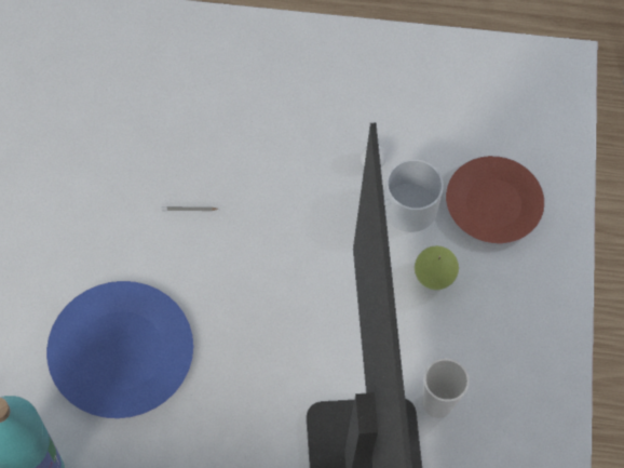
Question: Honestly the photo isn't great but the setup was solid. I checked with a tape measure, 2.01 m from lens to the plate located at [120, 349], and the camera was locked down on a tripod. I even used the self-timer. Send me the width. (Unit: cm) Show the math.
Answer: Distance ≈ 201.0 cm (from the question)
Endpoints: (46, 349), (192, 349)
Size in the image = 192 − 46 = 146 px
Focal length ≈ 1290 px
Physical size = distance × size in the image / focal length = 201.0 × 146 / 1290 = 22.7 cm
